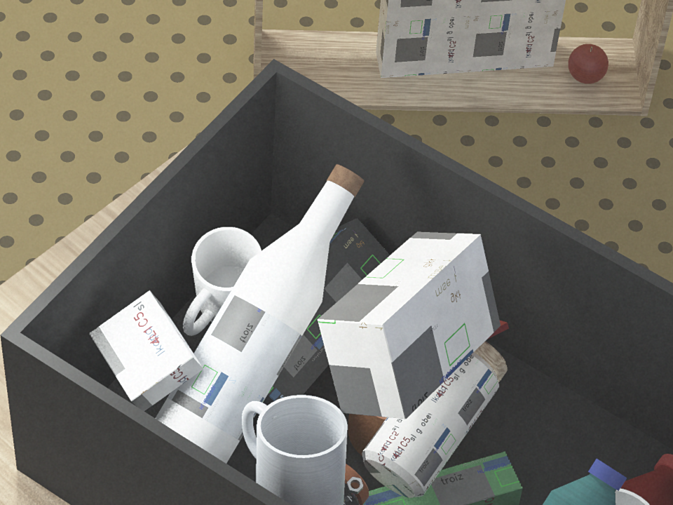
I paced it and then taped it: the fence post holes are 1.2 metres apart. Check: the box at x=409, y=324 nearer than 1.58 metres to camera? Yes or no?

No

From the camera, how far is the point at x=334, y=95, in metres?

2.1 metres

